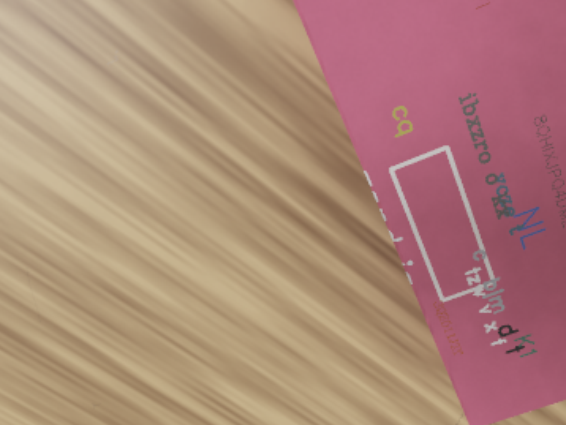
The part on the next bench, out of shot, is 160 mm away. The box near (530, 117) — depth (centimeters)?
13.1

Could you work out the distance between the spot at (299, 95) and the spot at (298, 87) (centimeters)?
0.2

